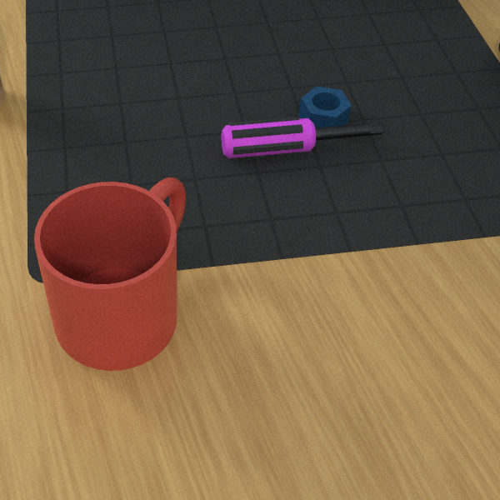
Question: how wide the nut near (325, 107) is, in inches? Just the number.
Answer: 1.4

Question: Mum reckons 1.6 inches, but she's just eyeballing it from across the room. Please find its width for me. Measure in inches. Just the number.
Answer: 1.4

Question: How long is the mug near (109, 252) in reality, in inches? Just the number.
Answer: 4.2

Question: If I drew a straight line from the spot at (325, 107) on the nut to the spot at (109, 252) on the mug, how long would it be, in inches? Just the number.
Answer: 8.7

